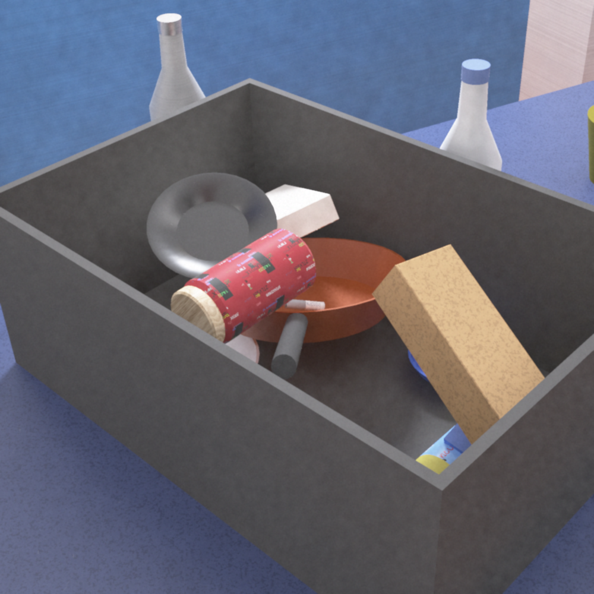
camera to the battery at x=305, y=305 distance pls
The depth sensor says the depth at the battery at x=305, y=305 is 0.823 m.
0.823 m
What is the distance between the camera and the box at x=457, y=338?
roughly 0.655 m
